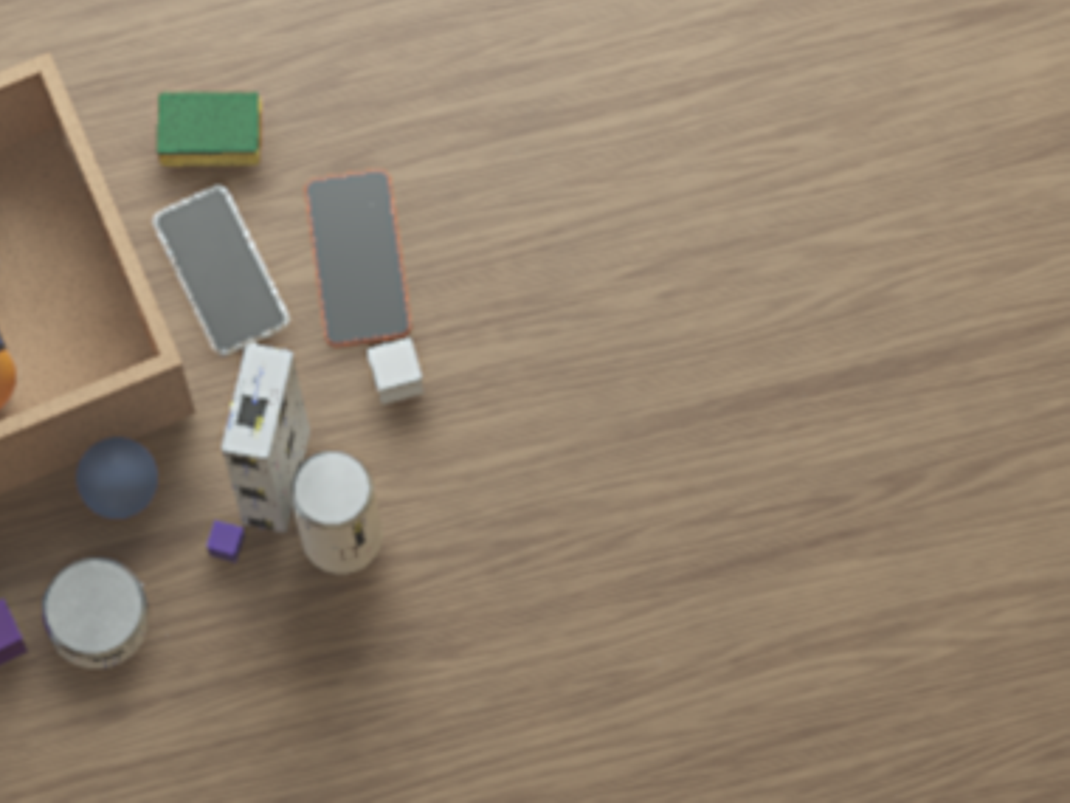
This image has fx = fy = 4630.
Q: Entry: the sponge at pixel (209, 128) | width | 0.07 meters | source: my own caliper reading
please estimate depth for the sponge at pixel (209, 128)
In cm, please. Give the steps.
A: Physical size = 7.0 cm (given)
Endpoints: (159, 128), (260, 128)
Size in the image = 260 - 159 = 101 px
Distance from the camera = focal length * physical size / size in the image = 4630 * 7.0 / 101 = 320.9 cm
